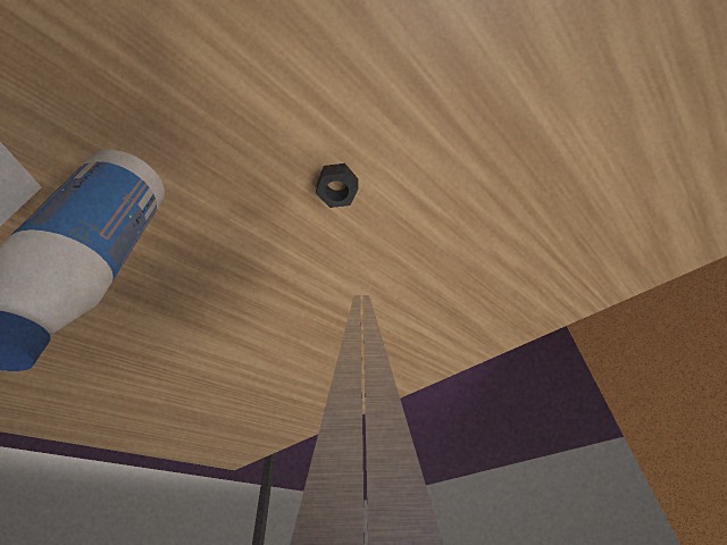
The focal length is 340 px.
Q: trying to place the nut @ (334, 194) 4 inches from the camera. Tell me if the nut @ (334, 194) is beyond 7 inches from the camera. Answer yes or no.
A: Yes.
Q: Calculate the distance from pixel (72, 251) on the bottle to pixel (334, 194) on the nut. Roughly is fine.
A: 6 inches.
